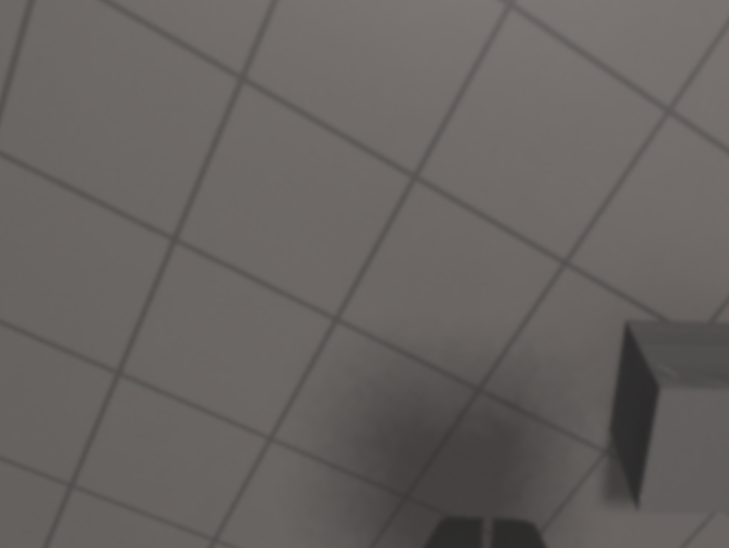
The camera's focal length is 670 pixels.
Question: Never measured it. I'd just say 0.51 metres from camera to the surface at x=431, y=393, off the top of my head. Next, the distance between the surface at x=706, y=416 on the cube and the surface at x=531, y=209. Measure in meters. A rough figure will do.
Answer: 0.05 metres

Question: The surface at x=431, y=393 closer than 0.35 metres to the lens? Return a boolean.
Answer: true

